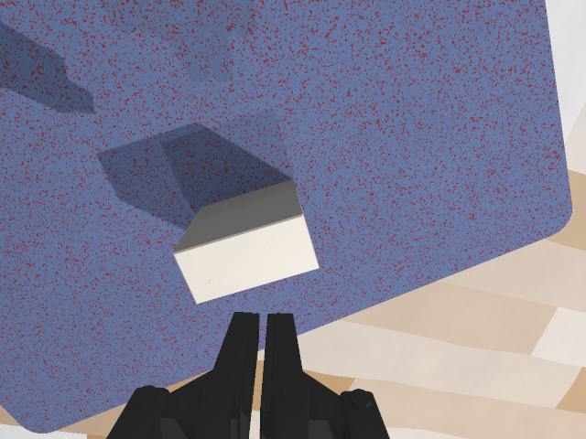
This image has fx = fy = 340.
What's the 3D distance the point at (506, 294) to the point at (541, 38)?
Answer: Approximately 0.183 metres.
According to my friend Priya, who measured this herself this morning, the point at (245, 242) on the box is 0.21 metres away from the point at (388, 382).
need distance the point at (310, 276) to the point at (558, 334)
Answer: Approximately 0.217 metres.
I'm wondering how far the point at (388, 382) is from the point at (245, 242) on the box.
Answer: 0.21 metres.
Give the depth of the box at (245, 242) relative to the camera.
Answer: Approximately 0.158 metres.
